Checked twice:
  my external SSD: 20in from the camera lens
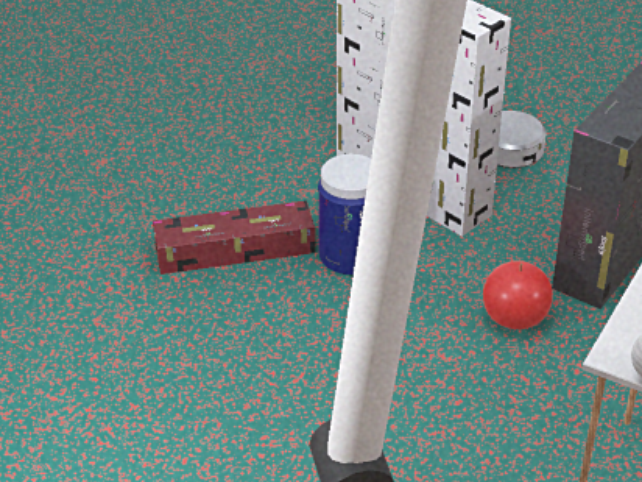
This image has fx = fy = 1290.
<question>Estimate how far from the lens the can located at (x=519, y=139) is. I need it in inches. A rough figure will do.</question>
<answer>~63in</answer>
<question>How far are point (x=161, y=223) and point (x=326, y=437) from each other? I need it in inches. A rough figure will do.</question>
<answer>~17in</answer>
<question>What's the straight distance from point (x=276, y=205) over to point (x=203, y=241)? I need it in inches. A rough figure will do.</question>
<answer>~4in</answer>
